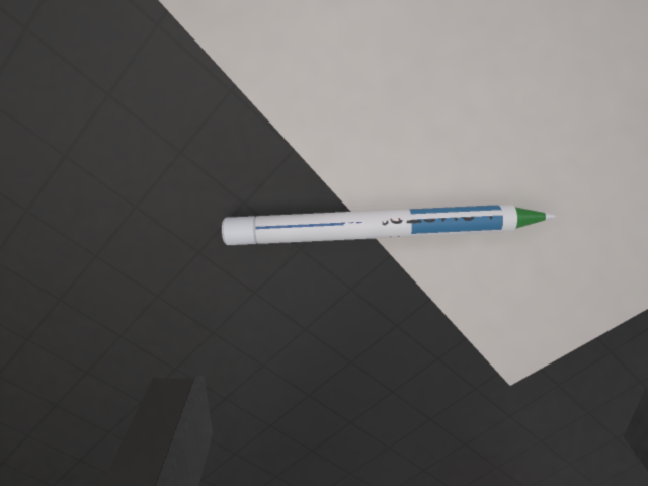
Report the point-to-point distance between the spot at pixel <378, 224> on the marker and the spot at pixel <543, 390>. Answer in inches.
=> 5.9
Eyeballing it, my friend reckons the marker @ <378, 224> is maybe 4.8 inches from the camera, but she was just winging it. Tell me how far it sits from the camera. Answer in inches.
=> 7.2
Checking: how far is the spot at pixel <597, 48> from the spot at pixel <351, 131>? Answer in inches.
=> 3.8
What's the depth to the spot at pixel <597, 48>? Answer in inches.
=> 6.5
